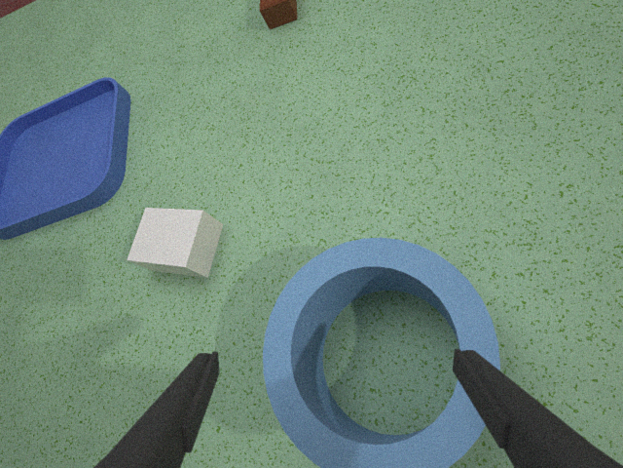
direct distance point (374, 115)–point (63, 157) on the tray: 31 centimeters
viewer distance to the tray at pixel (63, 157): 39 centimeters
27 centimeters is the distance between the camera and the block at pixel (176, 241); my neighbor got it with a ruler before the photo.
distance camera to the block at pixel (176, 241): 27 centimeters
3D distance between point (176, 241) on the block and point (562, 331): 24 centimeters
